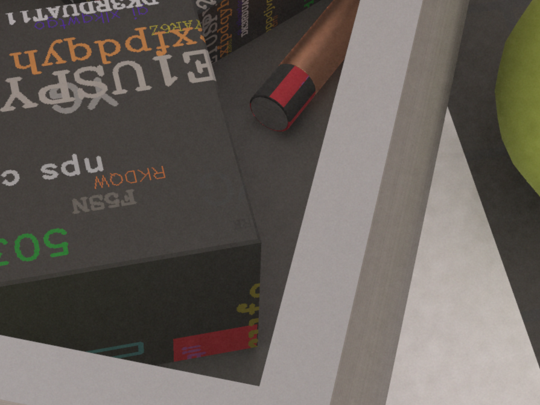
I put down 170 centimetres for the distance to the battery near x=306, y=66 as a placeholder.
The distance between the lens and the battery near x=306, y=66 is 53.3 centimetres.
